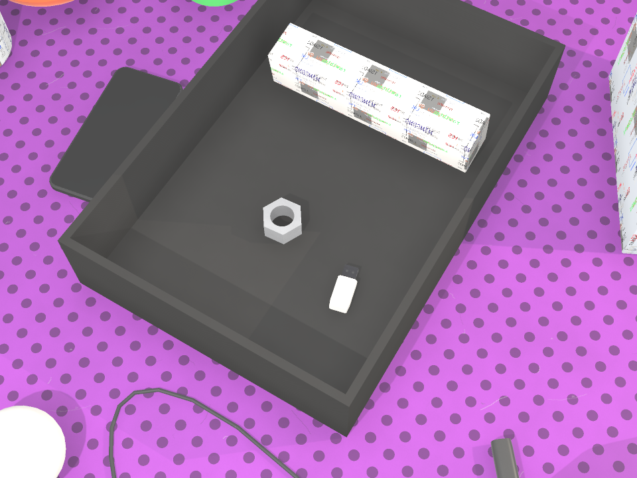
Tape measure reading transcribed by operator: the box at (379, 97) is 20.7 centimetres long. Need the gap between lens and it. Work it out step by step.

Physical size = 20.7 cm (your figure)
Endpoints: (274, 46), (481, 145)
Apparent size = √((481 - 274)² + (145 - 46)²) = 229 px
Focal length ≈ 900 px
Depth = focal length · physical size / apparent size = 900 · 20.7 / 229 = 81.4 cm
